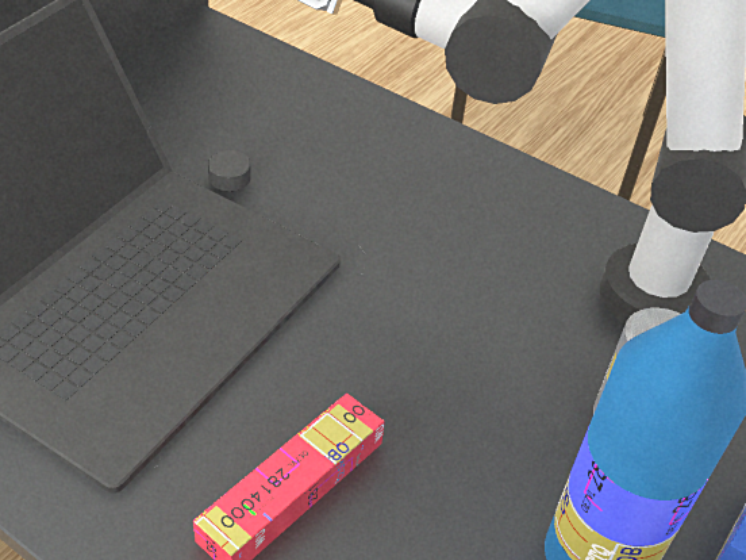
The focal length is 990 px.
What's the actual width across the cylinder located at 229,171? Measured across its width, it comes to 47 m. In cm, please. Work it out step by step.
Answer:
47 m can't be right, so I'll go by the picture.
Depth ≈ 111.0 cm
Endpoints: (208, 170), (250, 170)
Size in pixels = 250 − 208 = 42 px
Real size = depth × size in pixels / focal length = 111.0 × 42 / 990 = 4.7 cm
